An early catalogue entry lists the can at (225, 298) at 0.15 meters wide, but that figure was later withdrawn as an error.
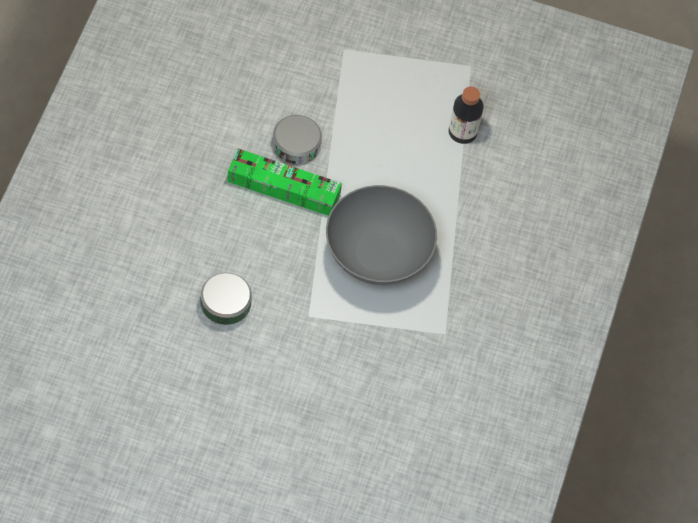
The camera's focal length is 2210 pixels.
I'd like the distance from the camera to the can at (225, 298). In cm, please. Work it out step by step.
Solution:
Actual size ≈ 8.4 cm
Edges: (200, 298), (251, 298)
Size in pixels = 251 - 200 = 51 px
Depth = focal length × actual size / size in pixels = 2210 × 8.4 / 51 = 364.0 cm
